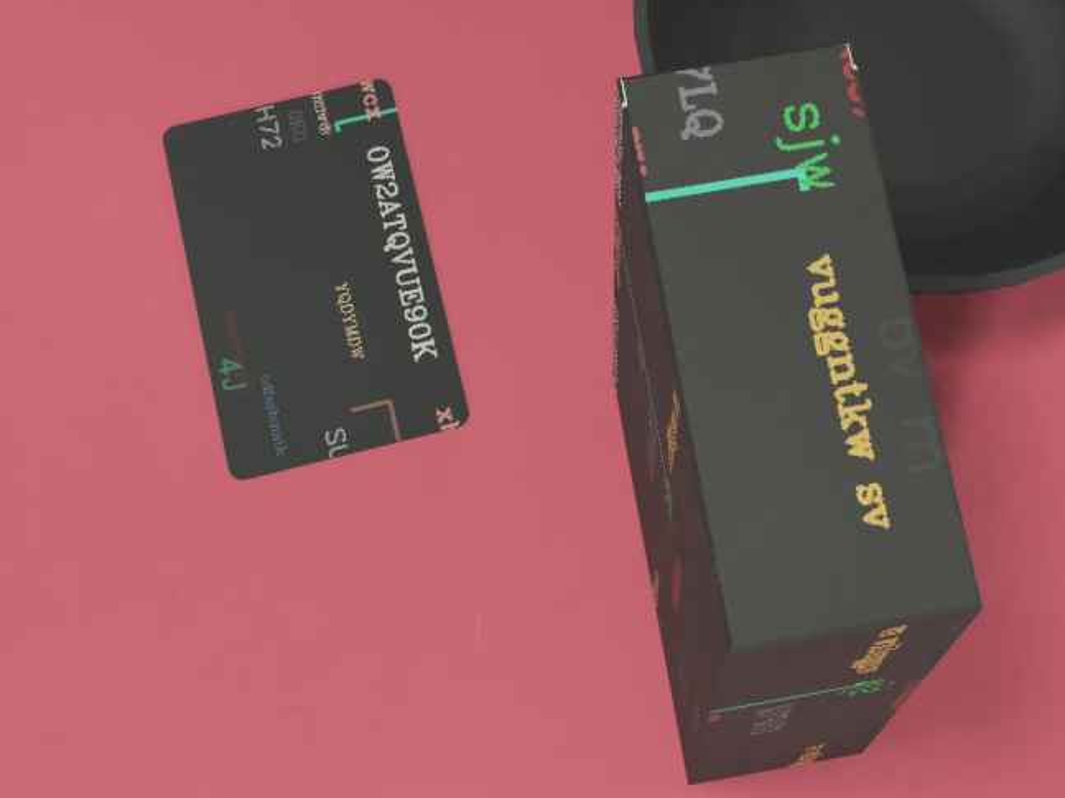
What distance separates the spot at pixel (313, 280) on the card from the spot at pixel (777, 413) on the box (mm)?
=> around 207 mm
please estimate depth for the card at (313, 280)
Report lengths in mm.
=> around 528 mm
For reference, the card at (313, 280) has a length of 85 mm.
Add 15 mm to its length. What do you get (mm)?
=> 100 mm
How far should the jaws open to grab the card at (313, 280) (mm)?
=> around 54 mm
